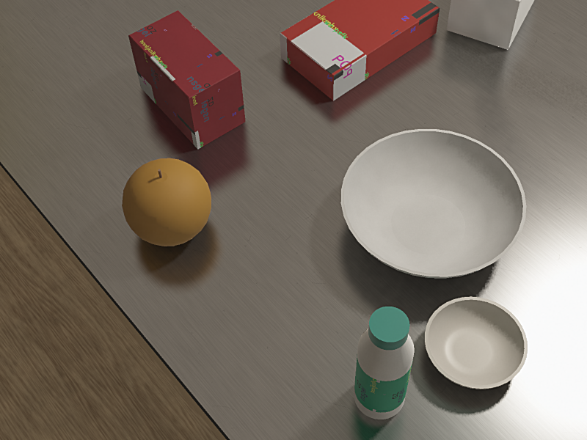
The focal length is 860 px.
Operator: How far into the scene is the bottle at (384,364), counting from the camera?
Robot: 650mm
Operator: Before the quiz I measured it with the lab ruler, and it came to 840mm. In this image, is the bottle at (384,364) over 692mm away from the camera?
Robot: Yes
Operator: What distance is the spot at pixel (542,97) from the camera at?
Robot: 1211mm
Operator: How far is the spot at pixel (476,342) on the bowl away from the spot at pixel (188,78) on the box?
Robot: 488mm
